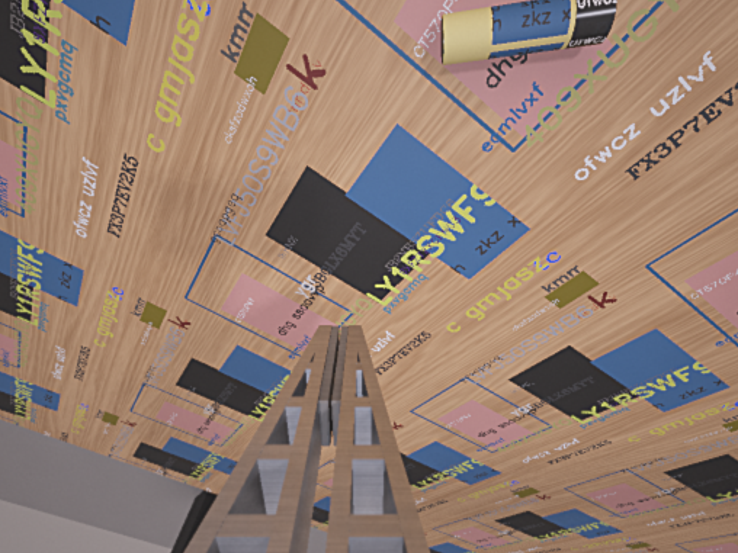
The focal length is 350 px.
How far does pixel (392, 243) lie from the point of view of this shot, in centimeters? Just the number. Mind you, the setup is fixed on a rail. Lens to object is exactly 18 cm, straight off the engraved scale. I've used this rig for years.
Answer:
18
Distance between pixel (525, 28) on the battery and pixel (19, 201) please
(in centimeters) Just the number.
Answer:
25.4
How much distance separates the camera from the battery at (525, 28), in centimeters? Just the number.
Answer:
10.9
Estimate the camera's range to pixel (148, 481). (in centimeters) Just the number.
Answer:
231
